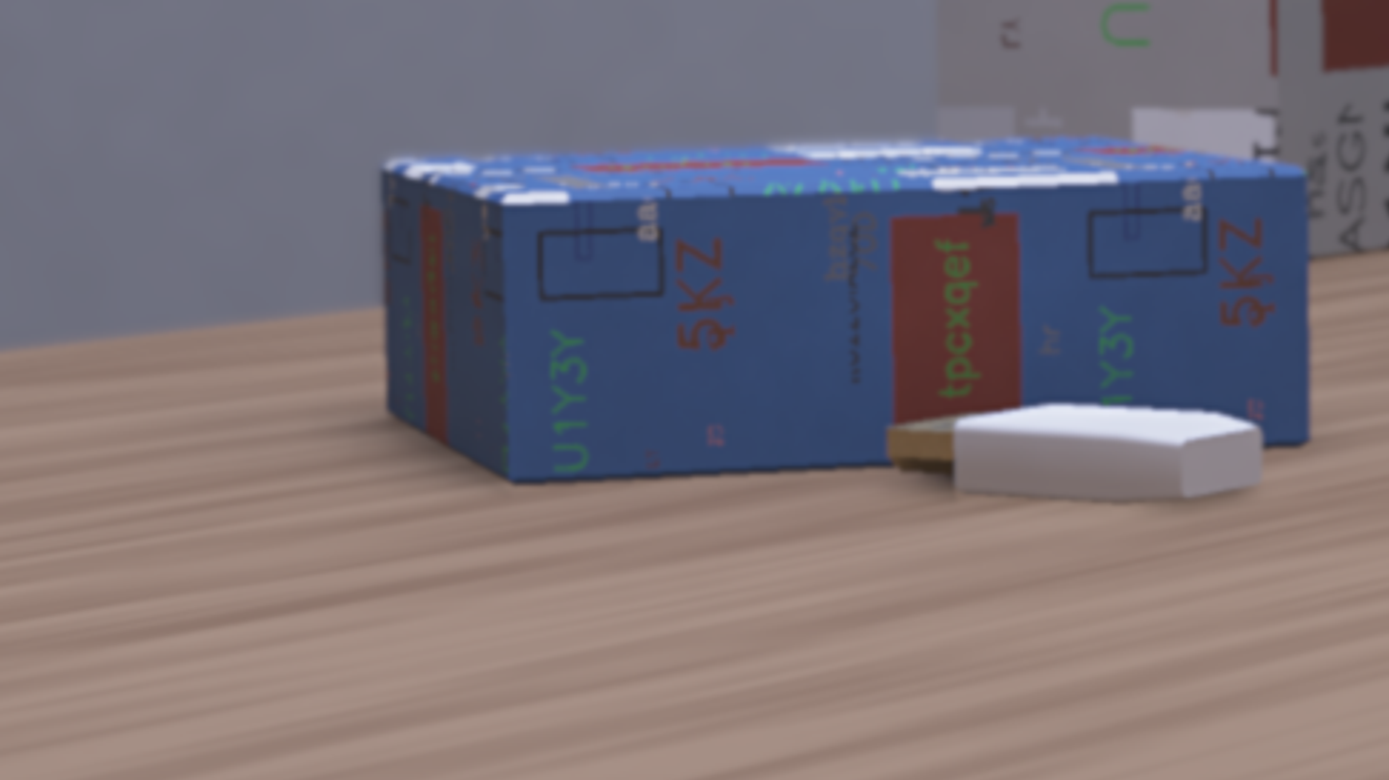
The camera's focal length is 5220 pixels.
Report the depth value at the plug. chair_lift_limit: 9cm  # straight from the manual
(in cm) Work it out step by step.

True size ~ 3.7 cm
Edge pixels: (887, 454), (1258, 454)
Size in the image = 1258 - 887 = 371 px
Depth = focal length * true size / size in the image = 5220 * 3.7 / 371 = 52.1 cm
